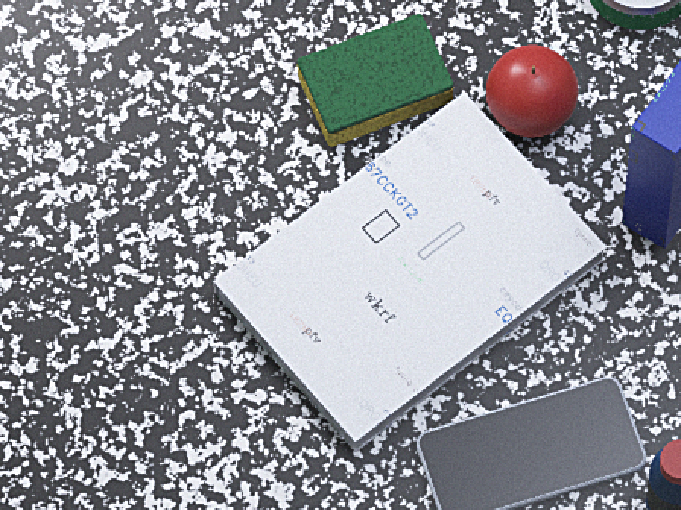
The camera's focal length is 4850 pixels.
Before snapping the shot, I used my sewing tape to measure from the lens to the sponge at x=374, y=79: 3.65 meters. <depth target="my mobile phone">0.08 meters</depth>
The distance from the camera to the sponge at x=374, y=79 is 3.65 meters.
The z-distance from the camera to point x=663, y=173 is 3.51 meters.
